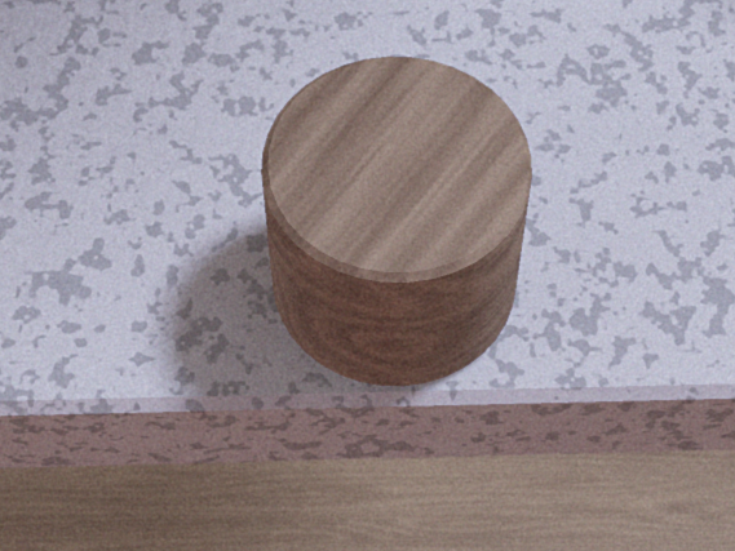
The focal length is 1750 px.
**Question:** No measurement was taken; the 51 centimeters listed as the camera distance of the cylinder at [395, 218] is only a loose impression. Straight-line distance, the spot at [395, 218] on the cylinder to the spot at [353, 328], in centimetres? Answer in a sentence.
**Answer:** The spot at [395, 218] on the cylinder and the spot at [353, 328] are 2.3 cm apart.

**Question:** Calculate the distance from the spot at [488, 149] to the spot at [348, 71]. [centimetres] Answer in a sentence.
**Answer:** The vector from the spot at [488, 149] to the spot at [348, 71] has a length of 2.9 cm.

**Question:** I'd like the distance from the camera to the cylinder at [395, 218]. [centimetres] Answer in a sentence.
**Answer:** The camera is separated from the cylinder at [395, 218] by 28.6 cm.

